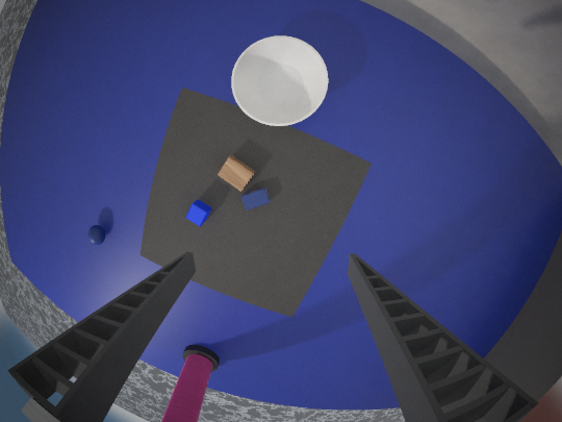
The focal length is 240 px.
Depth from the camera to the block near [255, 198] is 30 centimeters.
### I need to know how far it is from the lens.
30 centimeters.

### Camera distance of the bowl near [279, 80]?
About 26.3 centimeters.

